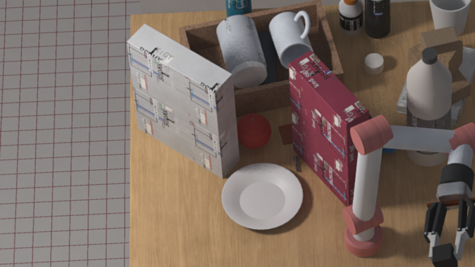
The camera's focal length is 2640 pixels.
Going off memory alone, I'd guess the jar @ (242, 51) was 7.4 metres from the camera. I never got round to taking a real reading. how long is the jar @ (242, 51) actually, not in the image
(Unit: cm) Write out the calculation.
Depth ≈ 535.9 cm
Opposite edges: (232, 16), (252, 86)
Span in the image = sqrt((252 - 232)^2 + (86 - 16)^2) = 73 px
Physical span = depth * span in the image / focal length = 535.9 * 73 / 2640 = 14.8 cm
